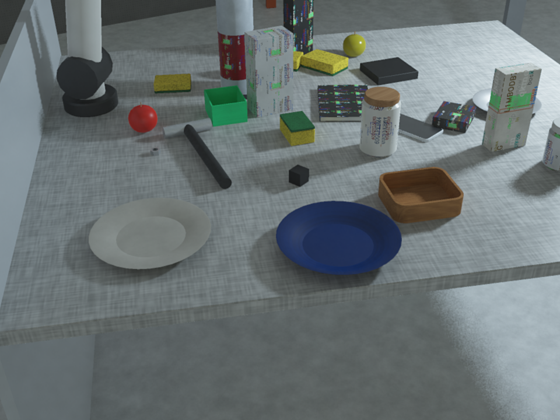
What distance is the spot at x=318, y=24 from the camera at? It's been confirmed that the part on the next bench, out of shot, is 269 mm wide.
4327 mm
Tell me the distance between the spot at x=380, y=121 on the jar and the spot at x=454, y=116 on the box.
241 mm
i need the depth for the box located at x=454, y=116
1532 mm
